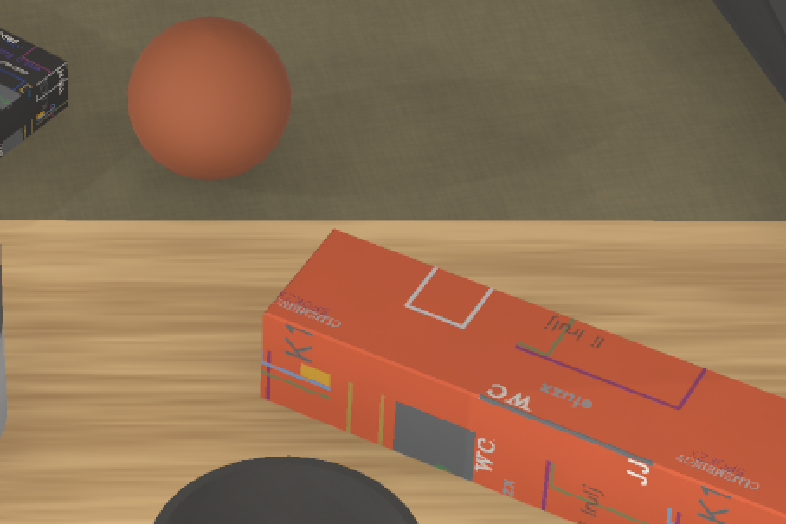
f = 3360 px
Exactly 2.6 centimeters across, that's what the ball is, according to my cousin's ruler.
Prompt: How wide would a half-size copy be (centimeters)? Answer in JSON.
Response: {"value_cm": 1.3}

